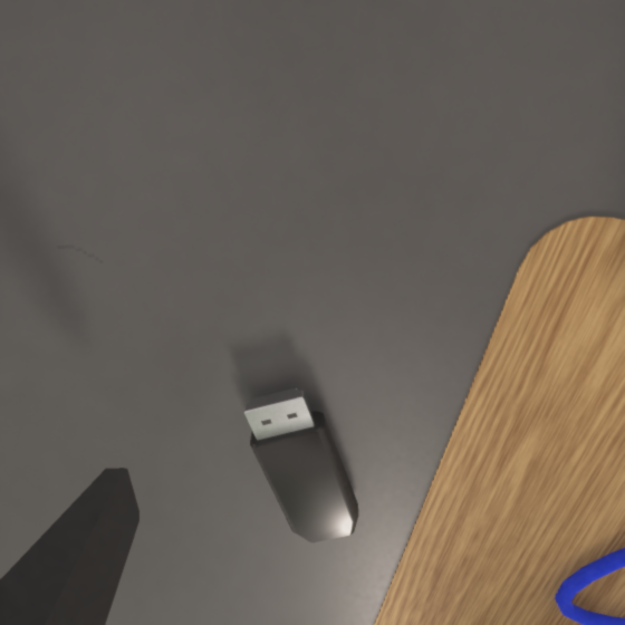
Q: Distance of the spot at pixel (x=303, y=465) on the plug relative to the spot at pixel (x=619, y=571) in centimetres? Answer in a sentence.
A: Going straight from the spot at pixel (x=303, y=465) on the plug to the spot at pixel (x=619, y=571) covers 10.6 cm.
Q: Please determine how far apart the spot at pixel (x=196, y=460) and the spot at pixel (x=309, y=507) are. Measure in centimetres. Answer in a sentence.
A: Going straight from the spot at pixel (x=196, y=460) to the spot at pixel (x=309, y=507) covers 3.1 cm.
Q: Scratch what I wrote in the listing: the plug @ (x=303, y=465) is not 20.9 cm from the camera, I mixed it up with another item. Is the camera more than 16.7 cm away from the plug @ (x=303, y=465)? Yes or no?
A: no
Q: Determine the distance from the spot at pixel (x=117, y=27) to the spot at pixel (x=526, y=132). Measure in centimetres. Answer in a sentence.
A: The spot at pixel (x=117, y=27) and the spot at pixel (x=526, y=132) are 7.3 cm apart.
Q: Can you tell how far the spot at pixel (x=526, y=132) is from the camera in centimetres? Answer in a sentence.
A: Along the camera's viewing axis, the spot at pixel (x=526, y=132) is 9.7 cm out.
